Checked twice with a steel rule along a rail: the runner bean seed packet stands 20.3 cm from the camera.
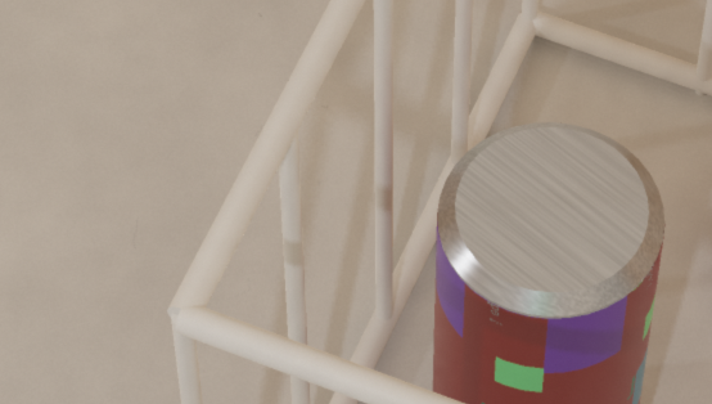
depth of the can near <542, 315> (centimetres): 71.3
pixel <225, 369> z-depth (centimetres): 85.4
